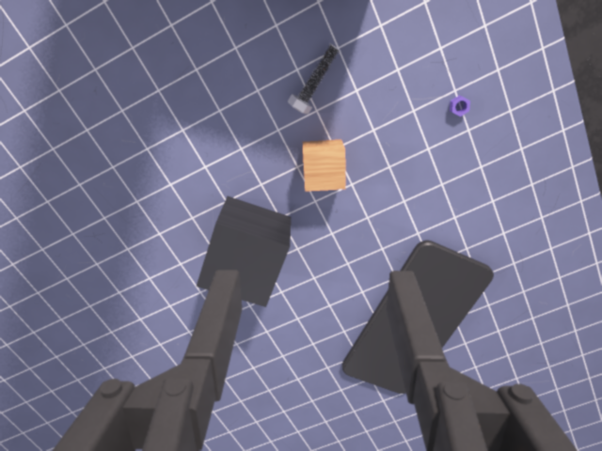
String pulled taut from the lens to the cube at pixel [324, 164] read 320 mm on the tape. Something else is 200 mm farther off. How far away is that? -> 520 mm
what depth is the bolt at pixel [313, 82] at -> around 314 mm
